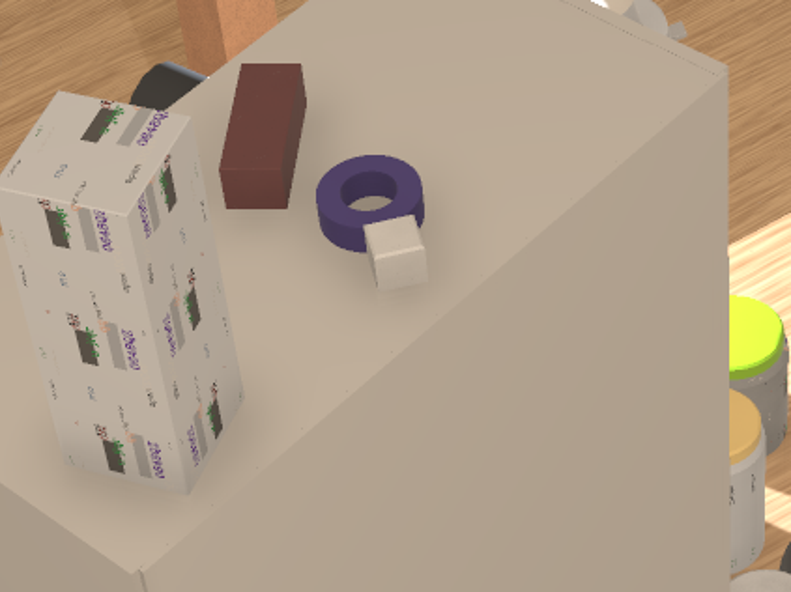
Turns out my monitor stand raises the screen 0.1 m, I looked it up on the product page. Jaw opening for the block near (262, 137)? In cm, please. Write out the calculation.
Distance ≈ 157.7 cm
Endpoints: (228, 129), (298, 142)
Apparent span = √((298 - 228)² + (142 - 129)²) = 71 px
Focal length ≈ 2810 px
True span = distance · apparent span / focal length = 157.7 · 71 / 2810 = 4.0 cm
